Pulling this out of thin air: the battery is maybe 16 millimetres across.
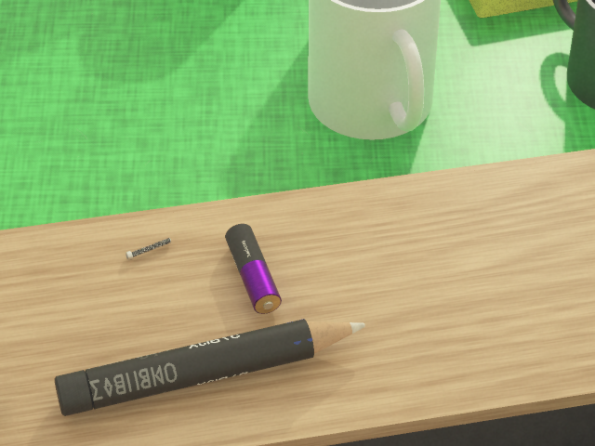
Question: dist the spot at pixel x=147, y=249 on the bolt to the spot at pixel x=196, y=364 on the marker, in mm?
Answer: 91 millimetres.

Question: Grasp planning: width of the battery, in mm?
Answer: 14 millimetres.

